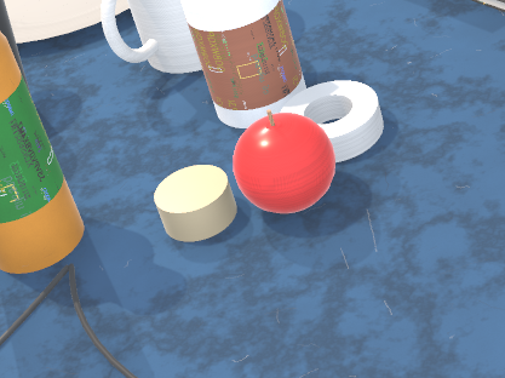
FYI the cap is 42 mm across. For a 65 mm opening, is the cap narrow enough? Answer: yes
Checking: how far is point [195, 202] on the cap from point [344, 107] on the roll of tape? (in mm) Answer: 123
